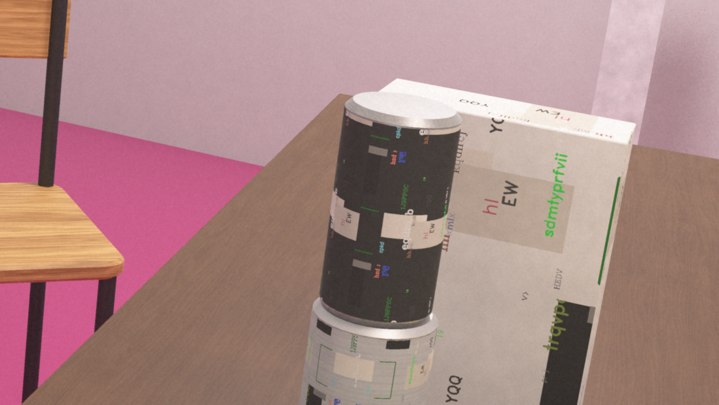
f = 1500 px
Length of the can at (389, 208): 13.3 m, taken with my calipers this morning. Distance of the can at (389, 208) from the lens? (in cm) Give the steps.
13.3 m can't be right, so I'll go by the picture.
Actual span ≈ 13.3 cm
Endpoints: (372, 326), (406, 94)
Apparent span = √((406 - 372)² + (326 - 94)²) = 234 px
Distance from the camera = focal length · actual span / apparent span = 1500 · 13.3 / 234 = 85.3 cm
